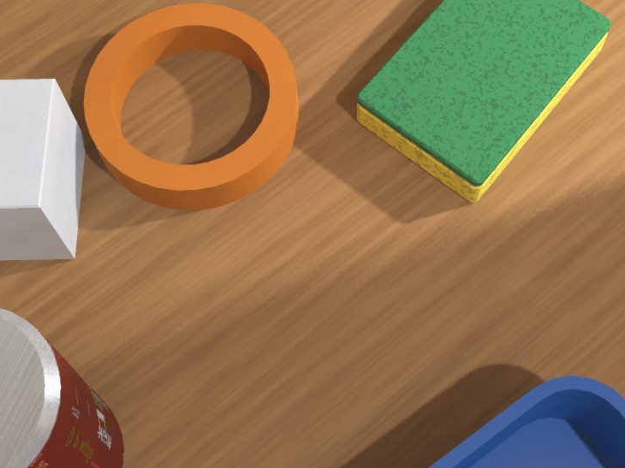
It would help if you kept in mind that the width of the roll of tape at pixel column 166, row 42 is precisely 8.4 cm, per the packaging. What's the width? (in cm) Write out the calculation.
Physical size = 8.4 cm (your figure)
So the width is 8.4 cm.
